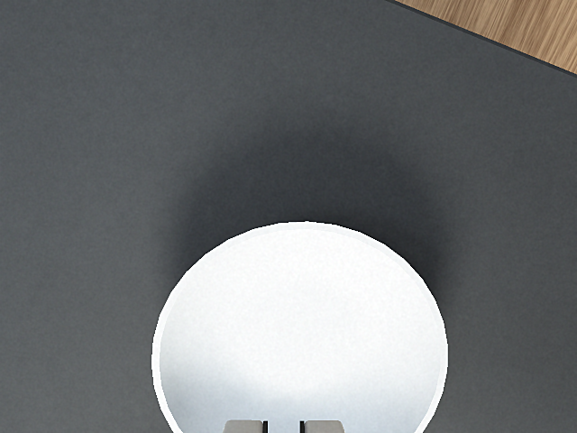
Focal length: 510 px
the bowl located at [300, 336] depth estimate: 23 centimeters
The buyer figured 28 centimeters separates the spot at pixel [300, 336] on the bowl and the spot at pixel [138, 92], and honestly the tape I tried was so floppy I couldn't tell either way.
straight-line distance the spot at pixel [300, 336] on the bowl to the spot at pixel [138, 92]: 13 centimeters
